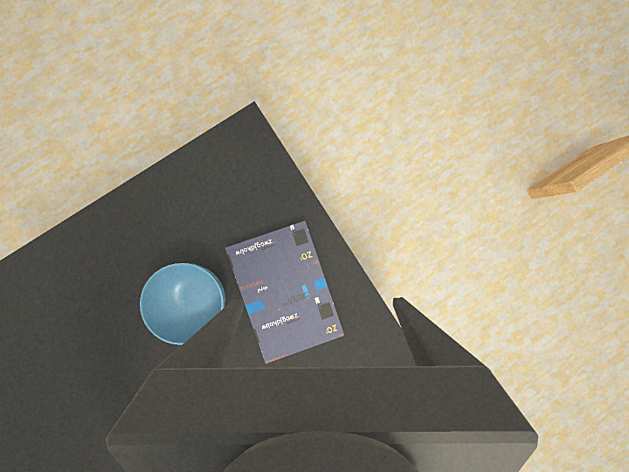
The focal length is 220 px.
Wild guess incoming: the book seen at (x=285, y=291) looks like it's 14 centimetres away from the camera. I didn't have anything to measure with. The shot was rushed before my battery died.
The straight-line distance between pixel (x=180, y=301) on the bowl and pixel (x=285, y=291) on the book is 20.7 centimetres.
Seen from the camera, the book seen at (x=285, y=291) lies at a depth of 42.7 centimetres.
